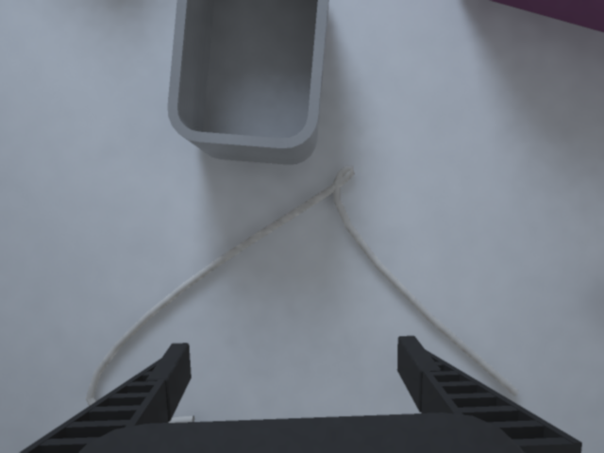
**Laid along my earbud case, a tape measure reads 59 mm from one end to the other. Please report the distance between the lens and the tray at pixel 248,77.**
210 mm.

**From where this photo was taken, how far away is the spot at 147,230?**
215 mm.

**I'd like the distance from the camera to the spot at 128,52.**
216 mm.

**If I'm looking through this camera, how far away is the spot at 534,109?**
208 mm.

